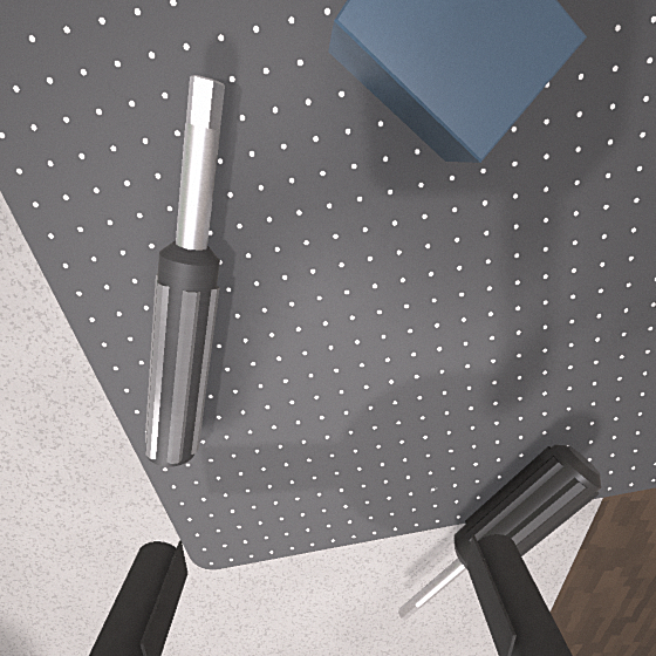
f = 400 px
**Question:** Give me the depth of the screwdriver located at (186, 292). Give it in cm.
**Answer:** About 10.3 cm.

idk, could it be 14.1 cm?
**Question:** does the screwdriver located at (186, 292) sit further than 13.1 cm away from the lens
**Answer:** No.

